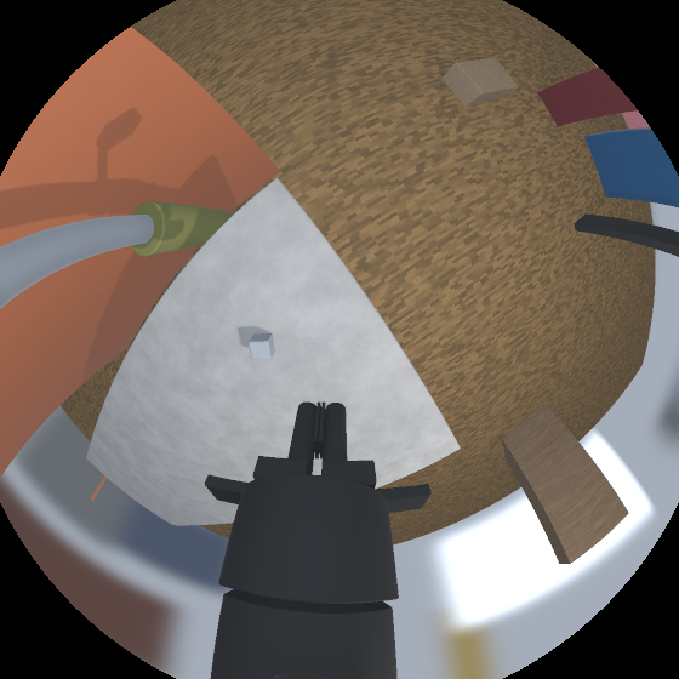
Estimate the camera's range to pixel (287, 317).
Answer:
33.9 centimetres
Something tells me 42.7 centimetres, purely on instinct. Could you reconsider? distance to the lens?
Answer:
33.9 centimetres
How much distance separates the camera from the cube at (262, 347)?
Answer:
32.5 centimetres
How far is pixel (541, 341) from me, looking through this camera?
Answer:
137.3 centimetres
